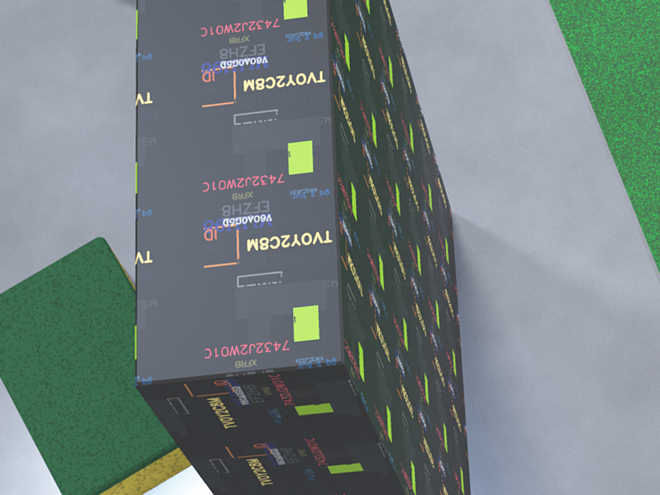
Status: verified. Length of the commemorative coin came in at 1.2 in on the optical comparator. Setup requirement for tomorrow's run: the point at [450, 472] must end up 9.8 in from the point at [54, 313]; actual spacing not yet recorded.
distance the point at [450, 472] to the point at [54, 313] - 8 in.
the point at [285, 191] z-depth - 23.5 in.
